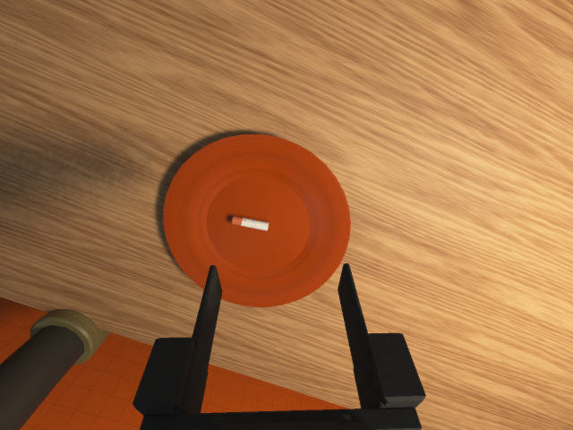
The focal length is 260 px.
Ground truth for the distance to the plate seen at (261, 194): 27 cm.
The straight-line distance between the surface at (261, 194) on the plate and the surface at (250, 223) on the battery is 3 cm.
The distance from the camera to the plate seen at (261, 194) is 27 cm.
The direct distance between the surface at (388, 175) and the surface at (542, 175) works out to 15 cm.
